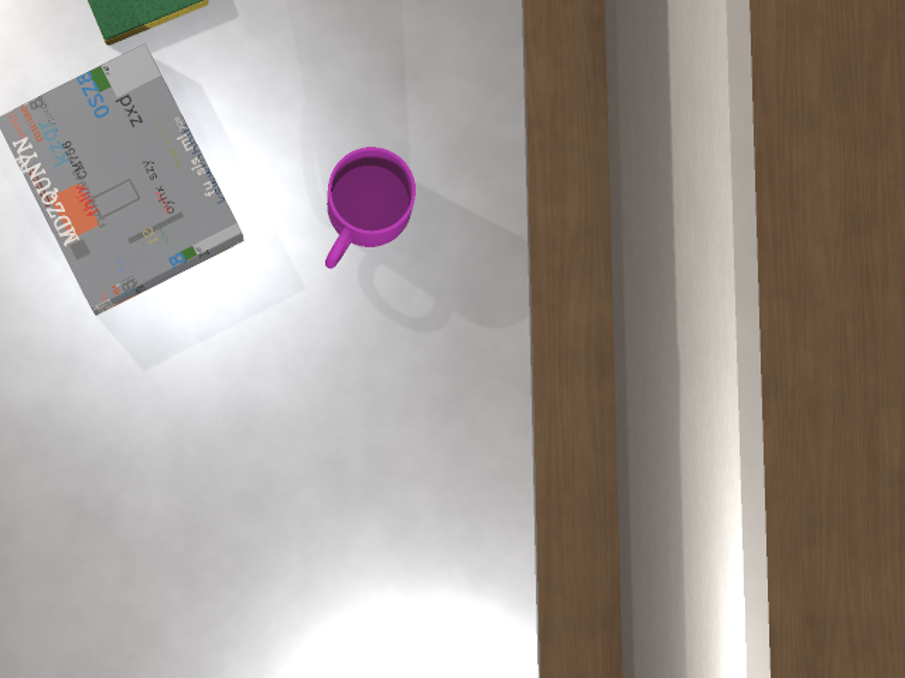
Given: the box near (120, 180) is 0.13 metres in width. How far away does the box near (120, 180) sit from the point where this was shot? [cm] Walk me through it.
True span ≈ 13.0 cm (given)
Opposite edges: (46, 216), (195, 142)
Apparent span = sqrt((195 - 46)^2 + (216 - 142)^2) = 166 px
Focal length ≈ 2970 px
Distance = focal length * true span / apparent span = 2970 * 13.0 / 166 = 232.6 cm
